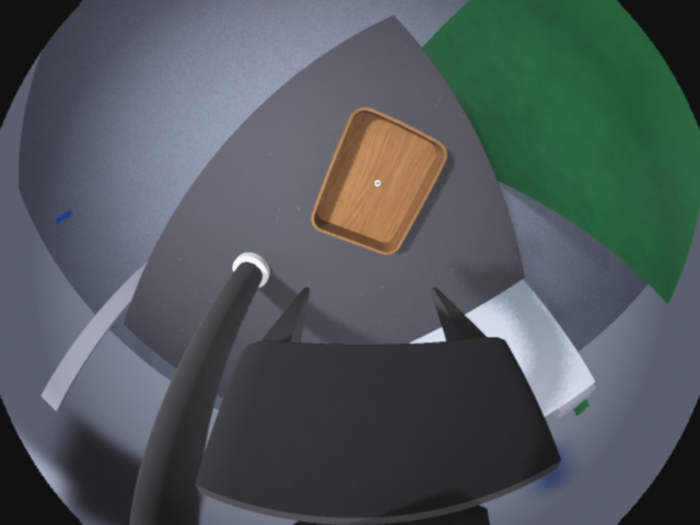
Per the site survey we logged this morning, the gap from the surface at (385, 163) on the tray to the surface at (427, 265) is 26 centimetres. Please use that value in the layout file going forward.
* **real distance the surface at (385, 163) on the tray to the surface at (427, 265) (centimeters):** 26
